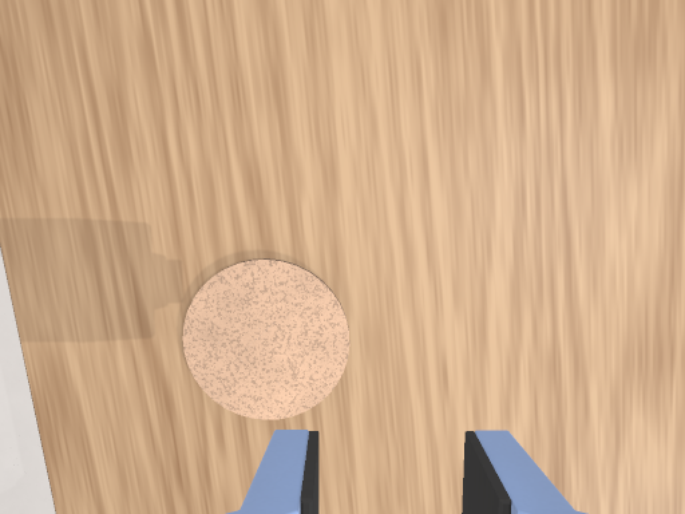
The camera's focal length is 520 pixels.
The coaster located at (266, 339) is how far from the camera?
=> ~12.5 inches
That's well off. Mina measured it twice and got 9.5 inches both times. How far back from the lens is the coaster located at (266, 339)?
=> 9.5 inches
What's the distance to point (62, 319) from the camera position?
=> ~9.6 inches
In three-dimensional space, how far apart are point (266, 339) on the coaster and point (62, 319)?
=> ~3.8 inches
